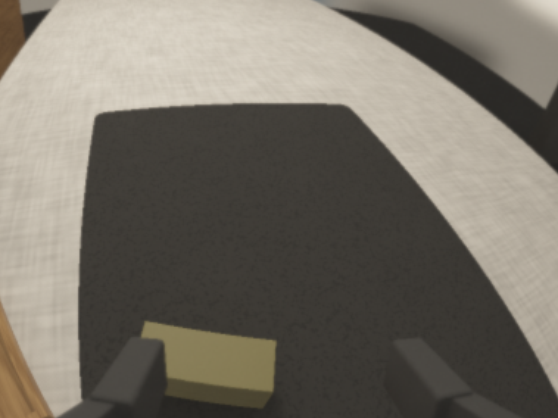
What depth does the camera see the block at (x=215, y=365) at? 16 centimeters
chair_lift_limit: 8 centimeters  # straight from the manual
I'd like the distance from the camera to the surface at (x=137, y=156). 31 centimeters
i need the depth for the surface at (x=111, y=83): 42 centimeters
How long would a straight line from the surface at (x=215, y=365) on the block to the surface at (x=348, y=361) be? 9 centimeters
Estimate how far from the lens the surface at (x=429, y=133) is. 47 centimeters
